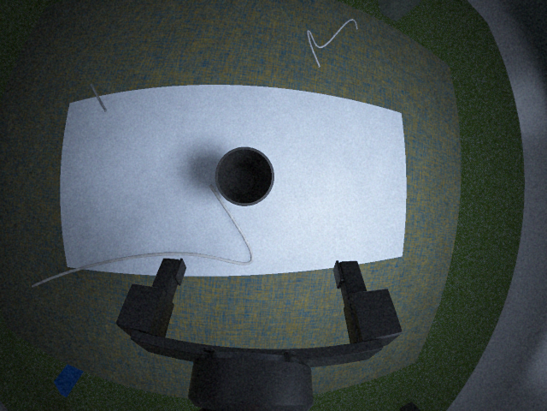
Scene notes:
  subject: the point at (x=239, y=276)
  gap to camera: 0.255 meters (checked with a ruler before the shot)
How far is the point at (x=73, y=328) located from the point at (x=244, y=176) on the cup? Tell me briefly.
Straight line: 0.377 meters.
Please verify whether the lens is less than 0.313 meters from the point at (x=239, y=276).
yep
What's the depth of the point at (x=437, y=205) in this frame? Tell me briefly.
That's 0.321 meters.
